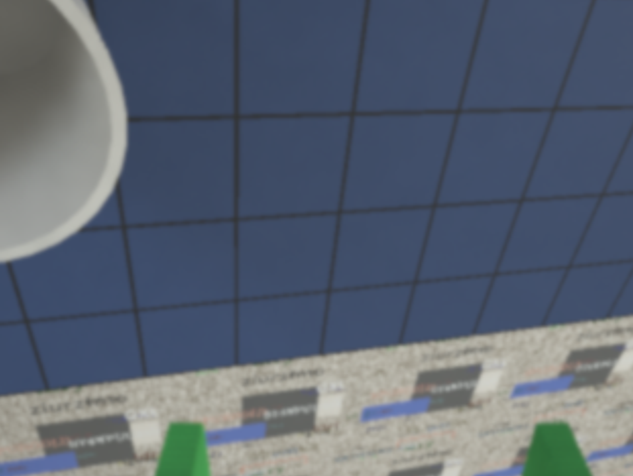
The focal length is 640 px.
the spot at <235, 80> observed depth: 0.223 meters
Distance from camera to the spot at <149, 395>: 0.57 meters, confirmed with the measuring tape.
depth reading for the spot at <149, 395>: 0.57 meters
